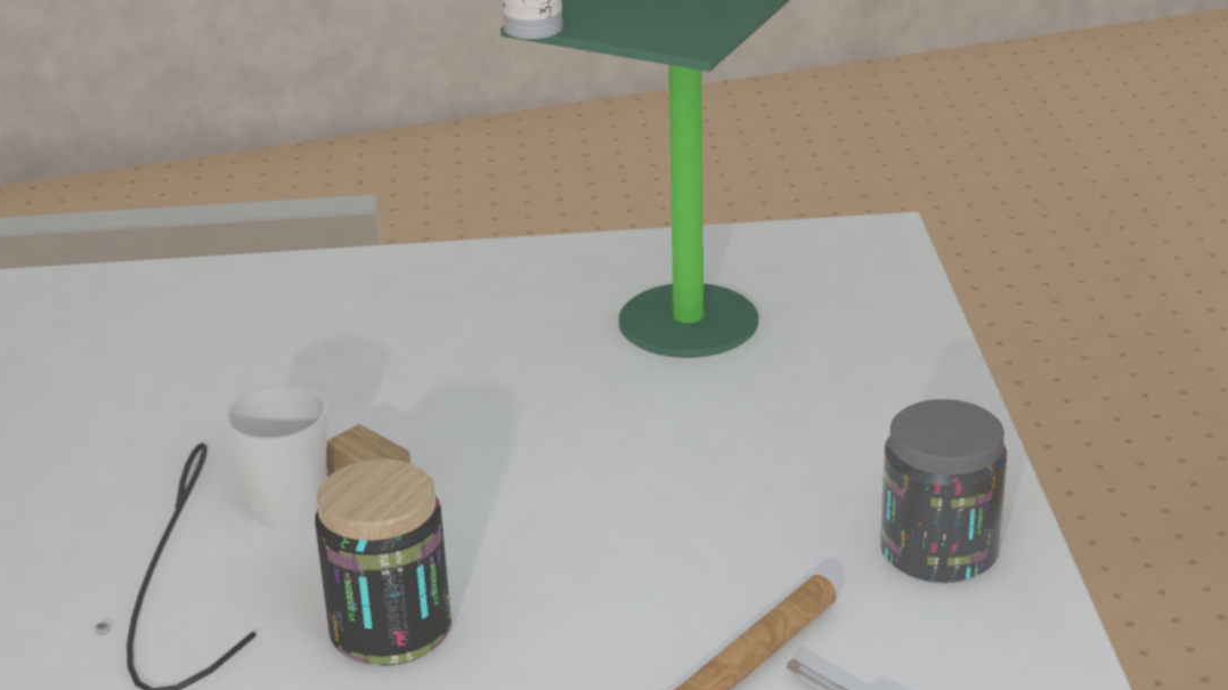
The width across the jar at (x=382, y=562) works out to 0.3 feet.
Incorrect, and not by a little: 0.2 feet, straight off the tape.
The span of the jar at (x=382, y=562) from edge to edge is 0.2 feet.
